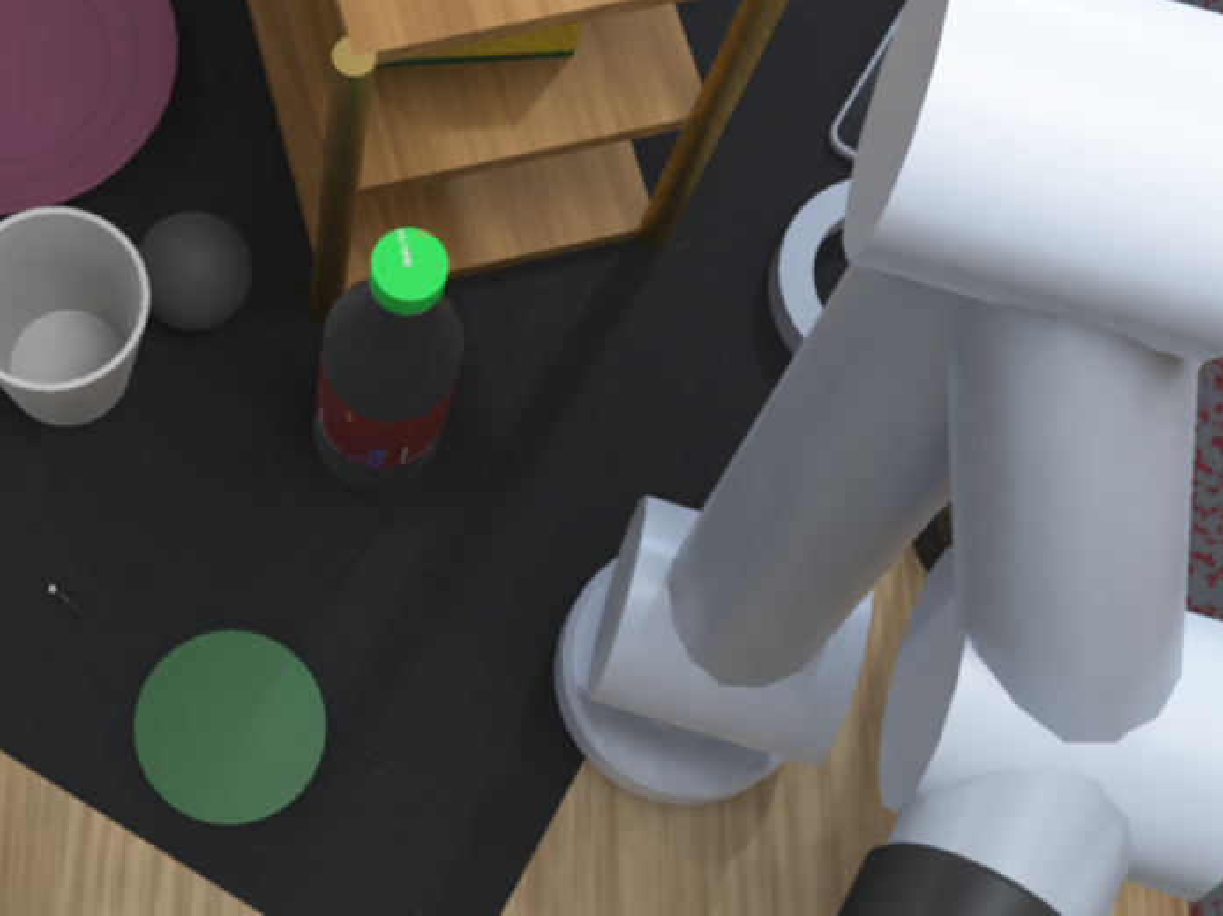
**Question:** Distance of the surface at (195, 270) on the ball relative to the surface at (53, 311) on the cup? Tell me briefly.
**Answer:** My estimate is 8.6 centimeters.

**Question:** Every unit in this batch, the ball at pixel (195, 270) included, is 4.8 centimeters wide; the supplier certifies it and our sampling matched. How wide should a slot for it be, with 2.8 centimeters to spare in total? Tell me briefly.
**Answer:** That would be 7.6 centimeters.

